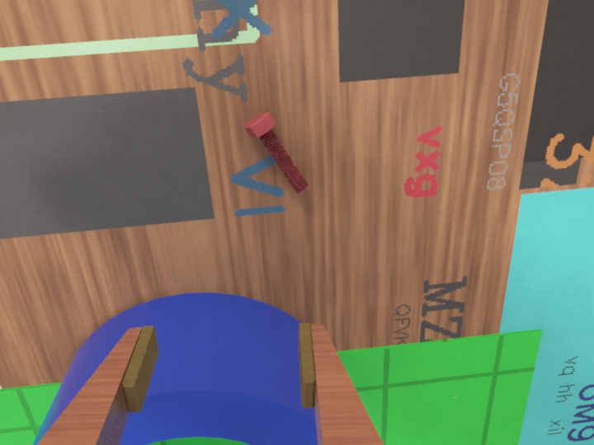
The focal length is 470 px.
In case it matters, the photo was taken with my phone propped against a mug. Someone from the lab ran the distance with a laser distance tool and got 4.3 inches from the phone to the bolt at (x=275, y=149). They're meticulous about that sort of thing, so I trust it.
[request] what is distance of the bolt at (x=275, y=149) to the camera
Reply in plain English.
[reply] Depth: 4.3 inches.
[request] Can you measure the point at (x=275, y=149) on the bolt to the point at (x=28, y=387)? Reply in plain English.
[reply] 4 inches
